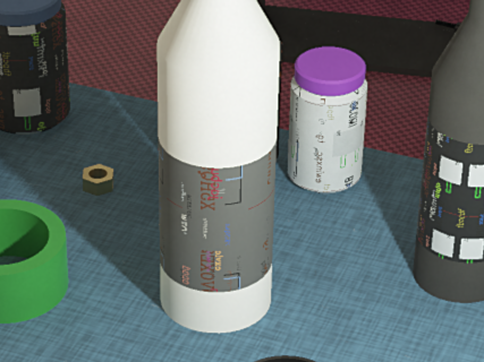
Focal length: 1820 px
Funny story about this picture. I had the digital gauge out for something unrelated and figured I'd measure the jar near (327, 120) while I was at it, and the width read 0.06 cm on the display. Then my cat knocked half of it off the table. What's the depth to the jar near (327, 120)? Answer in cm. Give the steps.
0.06 cm can't be right, so I'll go by the picture.
True size ~ 6.3 cm
Endpoints: (289, 118), (364, 121)
Size in the image = sqrt((364 - 289)**2 + (121 - 118)**2) = 75 px
Depth = focal length * true size / size in the image = 1820 * 6.3 / 75 = 152.9 cm
